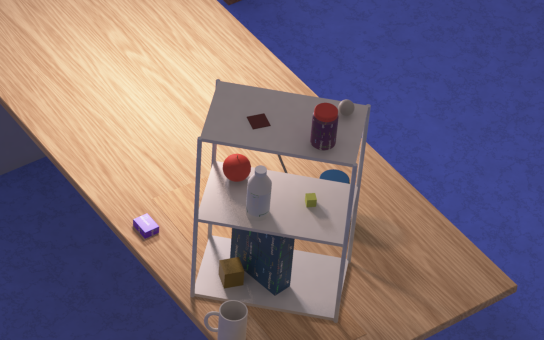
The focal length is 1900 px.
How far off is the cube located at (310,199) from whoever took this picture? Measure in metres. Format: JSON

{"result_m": 4.78}

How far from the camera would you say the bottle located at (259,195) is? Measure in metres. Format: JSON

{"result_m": 4.69}

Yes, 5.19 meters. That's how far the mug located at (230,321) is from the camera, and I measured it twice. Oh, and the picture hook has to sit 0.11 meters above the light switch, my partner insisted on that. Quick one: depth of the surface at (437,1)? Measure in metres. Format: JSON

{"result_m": 7.8}

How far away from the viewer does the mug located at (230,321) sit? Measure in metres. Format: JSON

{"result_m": 5.19}

